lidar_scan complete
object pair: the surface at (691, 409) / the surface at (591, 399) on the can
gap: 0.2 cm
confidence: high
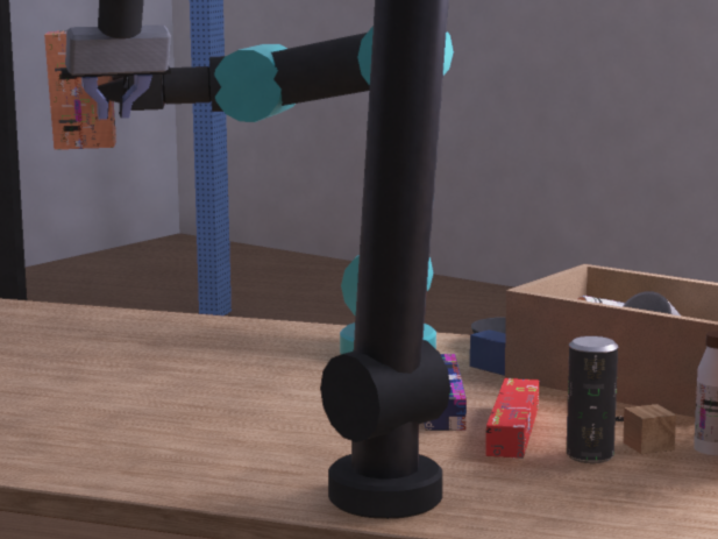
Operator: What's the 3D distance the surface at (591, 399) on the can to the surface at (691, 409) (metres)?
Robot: I think there's been a mix-up: it looks like 0.2 m, not 0.2 cm.
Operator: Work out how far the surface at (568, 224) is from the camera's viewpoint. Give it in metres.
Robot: 5 m.
